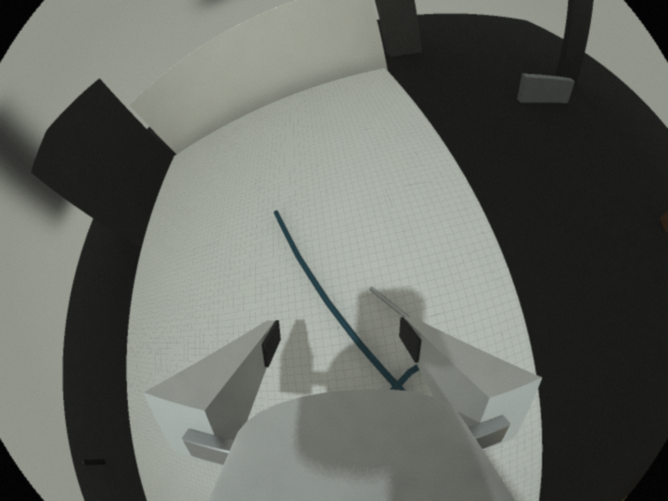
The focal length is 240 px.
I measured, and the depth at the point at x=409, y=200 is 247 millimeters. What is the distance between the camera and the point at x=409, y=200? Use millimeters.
That's 247 millimeters.
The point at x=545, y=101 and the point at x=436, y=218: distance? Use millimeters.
Straight line: 1993 millimeters.
